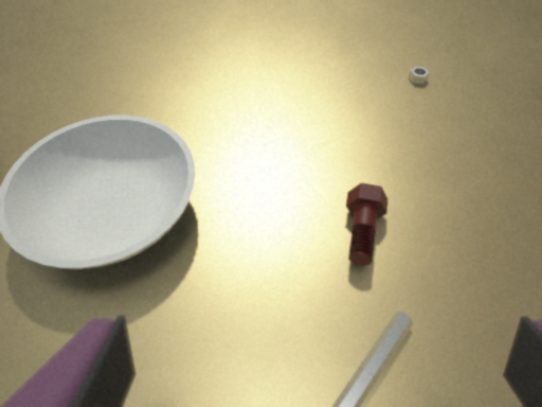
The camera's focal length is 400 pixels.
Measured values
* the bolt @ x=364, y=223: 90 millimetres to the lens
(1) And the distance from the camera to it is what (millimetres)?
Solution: 90 mm
